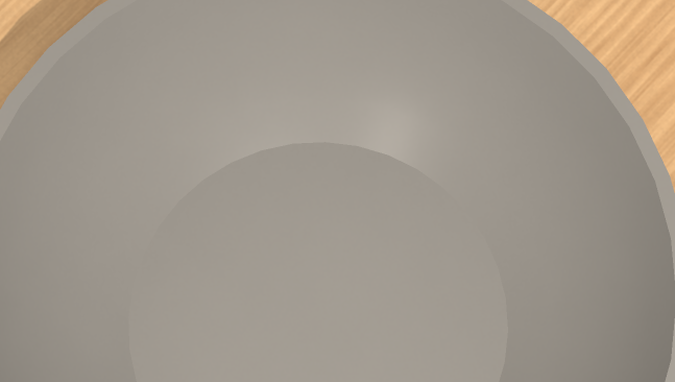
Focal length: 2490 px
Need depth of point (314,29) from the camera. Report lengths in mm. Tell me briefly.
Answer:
The range from the camera to point (314,29) is 492mm.
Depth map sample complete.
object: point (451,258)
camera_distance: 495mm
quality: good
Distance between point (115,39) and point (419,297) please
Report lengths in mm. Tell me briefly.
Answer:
Point (115,39) and point (419,297) are 79mm apart.
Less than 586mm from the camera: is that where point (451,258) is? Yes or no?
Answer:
yes
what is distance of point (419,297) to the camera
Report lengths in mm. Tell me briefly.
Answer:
The depth of point (419,297) is 493mm.
